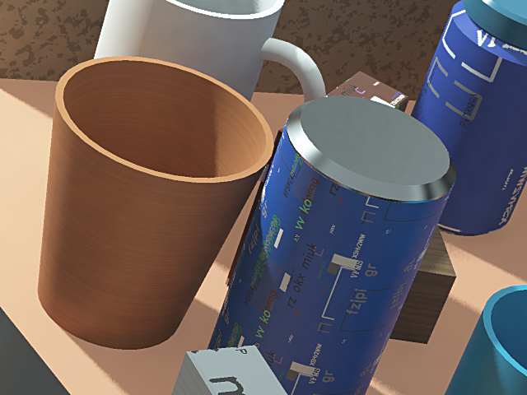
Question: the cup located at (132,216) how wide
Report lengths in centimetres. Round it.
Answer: 8 cm

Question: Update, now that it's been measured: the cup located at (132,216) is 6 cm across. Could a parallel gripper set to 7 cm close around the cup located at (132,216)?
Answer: yes

